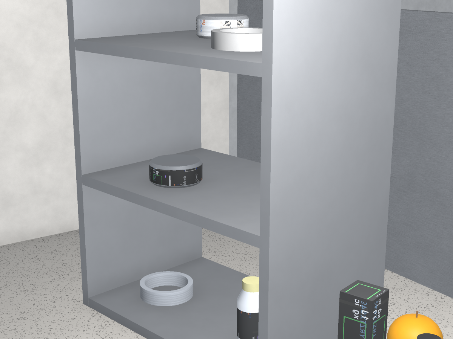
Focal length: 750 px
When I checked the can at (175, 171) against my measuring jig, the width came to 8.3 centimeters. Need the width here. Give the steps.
Actual size ≈ 8.3 cm (as stated)
So the width is 8.3 cm.
